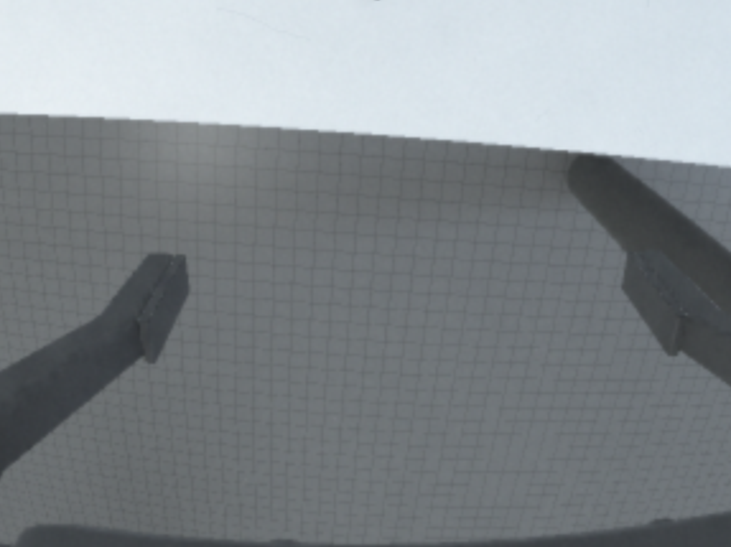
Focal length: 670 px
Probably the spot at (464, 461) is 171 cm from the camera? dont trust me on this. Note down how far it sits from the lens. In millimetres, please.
1314mm
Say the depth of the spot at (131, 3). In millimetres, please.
350mm
